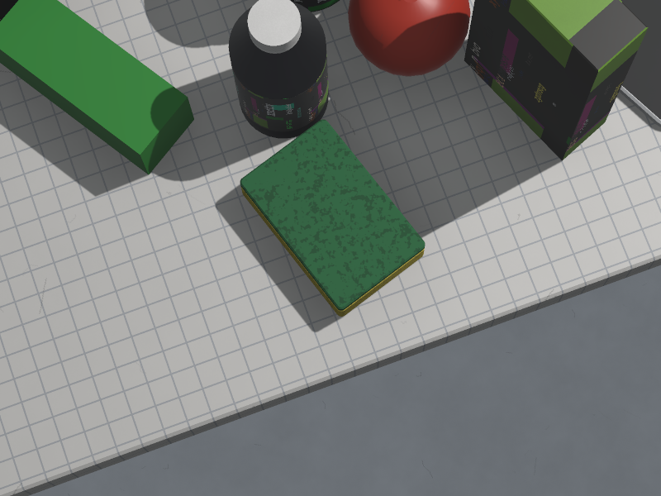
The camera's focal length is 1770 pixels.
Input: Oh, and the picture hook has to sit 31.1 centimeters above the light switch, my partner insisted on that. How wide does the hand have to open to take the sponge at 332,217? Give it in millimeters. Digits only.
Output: 69
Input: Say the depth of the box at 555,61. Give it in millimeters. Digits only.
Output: 991
